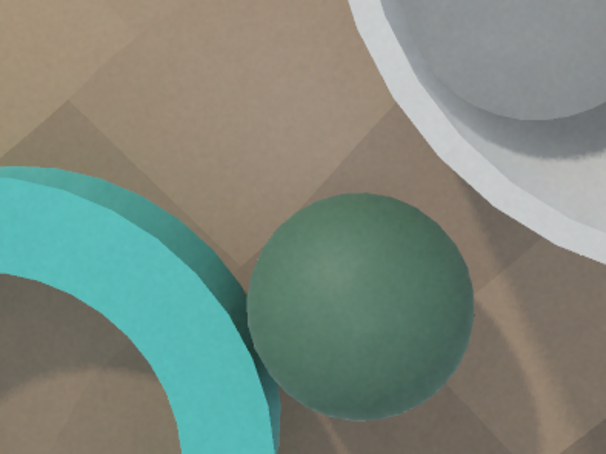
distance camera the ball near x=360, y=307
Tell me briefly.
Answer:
12.3 cm or so.
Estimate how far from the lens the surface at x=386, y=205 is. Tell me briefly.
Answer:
Close to 13.5 cm.
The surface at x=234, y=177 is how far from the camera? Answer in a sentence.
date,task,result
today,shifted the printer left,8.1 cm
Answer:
The surface at x=234, y=177 sits about 16.2 cm away.
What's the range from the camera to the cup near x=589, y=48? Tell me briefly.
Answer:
Close to 15.3 cm.
